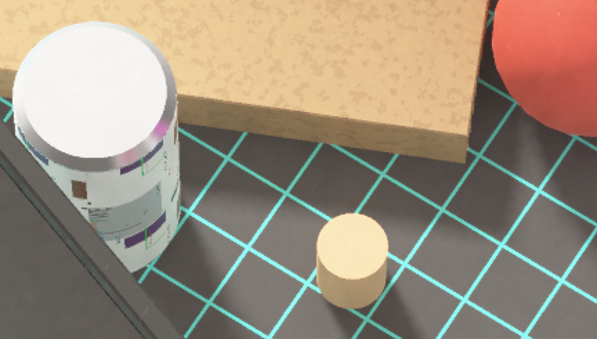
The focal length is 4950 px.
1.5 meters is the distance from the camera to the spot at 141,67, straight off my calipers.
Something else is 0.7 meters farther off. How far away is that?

Going by the figure you gave, it's 2.2 meters.

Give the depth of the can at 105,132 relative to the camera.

Depth: 1.49 meters.

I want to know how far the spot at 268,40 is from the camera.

The depth is 1.58 meters.

